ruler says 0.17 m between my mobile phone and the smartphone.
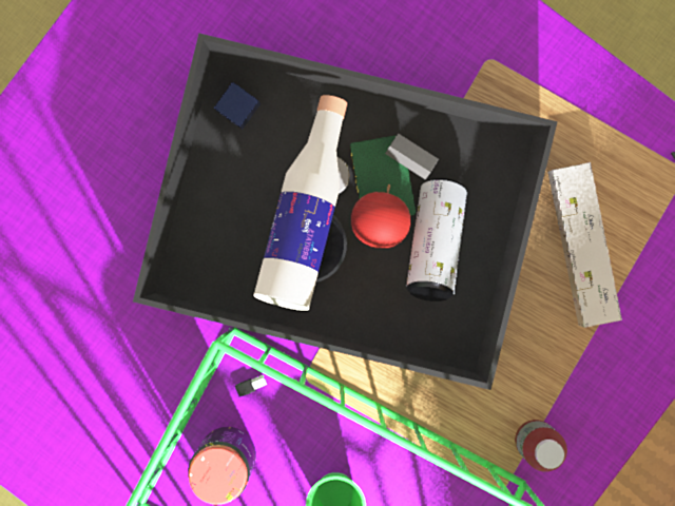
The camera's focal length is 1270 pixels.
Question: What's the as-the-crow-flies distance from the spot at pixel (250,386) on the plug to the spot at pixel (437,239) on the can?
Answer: 0.28 m

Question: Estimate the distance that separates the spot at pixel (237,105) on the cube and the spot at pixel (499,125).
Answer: 0.31 m

